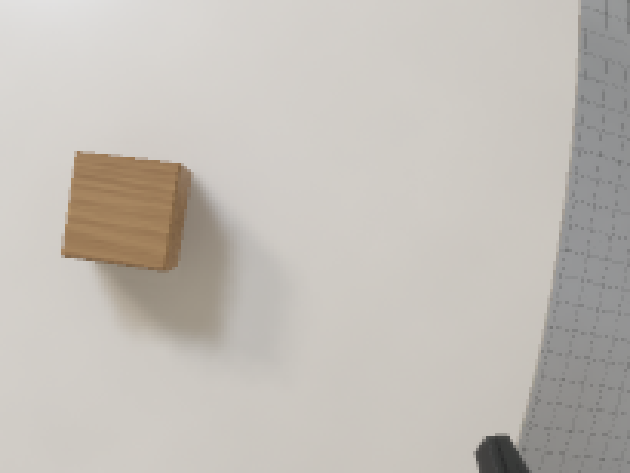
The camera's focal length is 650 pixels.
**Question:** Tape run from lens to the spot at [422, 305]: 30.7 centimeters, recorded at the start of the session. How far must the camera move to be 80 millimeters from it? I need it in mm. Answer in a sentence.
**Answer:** That would be 227 millimeters.

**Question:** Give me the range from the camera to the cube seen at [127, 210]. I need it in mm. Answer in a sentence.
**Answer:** In camera coordinates, the cube seen at [127, 210] has a depth of 250 millimeters.

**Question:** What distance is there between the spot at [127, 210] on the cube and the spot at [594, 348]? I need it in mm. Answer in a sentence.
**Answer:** The vector from the spot at [127, 210] on the cube to the spot at [594, 348] has a length of 1370 millimeters.

